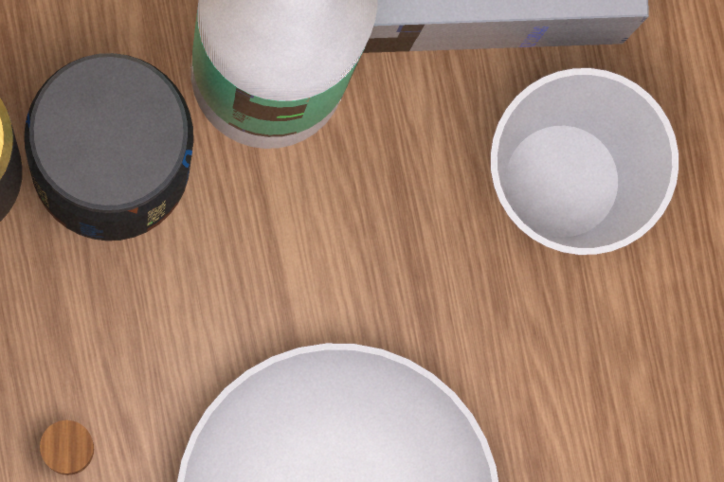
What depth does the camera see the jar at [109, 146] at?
Roughly 1.33 m.
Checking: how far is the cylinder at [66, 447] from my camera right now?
Roughly 1.4 m.
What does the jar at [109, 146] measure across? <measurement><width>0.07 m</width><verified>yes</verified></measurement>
0.07 m.
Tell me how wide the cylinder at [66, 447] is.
Roughly 0.02 m.
